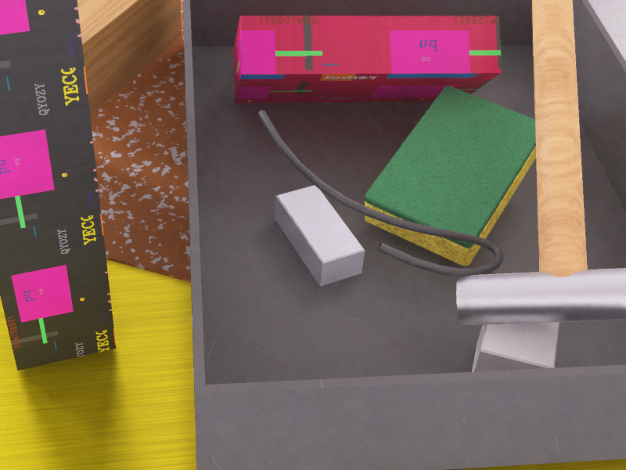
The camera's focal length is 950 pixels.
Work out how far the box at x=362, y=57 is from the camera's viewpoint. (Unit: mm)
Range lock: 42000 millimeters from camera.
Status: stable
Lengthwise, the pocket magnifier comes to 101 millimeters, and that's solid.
Roughly 626 millimeters. The 42000 millimeters figure must have the wrong number or unit.

